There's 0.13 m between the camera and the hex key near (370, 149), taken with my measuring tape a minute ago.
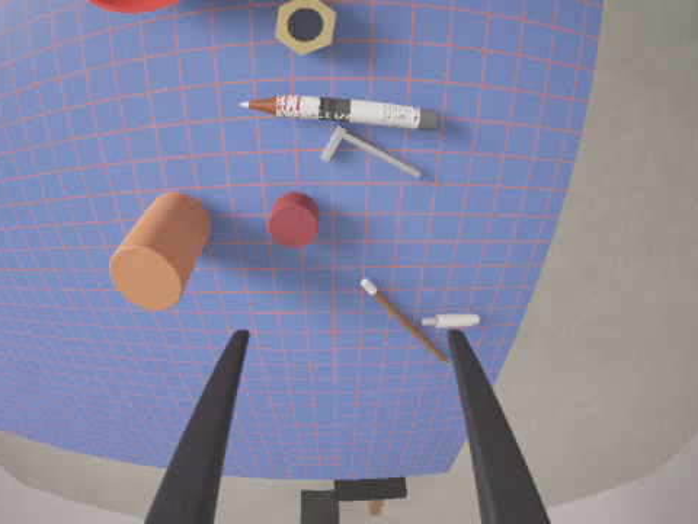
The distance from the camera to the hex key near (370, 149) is 0.13 m.
